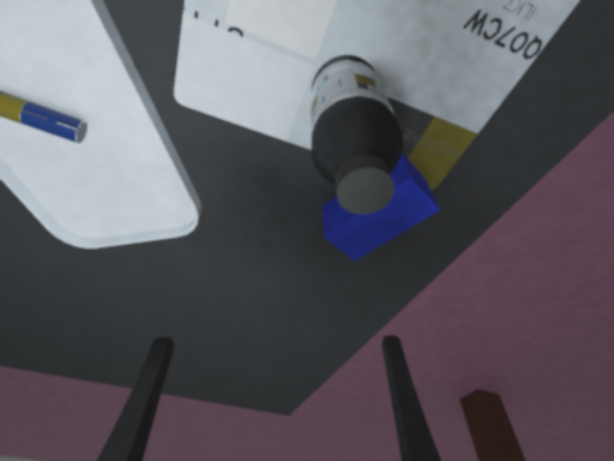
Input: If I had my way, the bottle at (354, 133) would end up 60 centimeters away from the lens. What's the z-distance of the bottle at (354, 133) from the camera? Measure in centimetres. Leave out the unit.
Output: 18.8
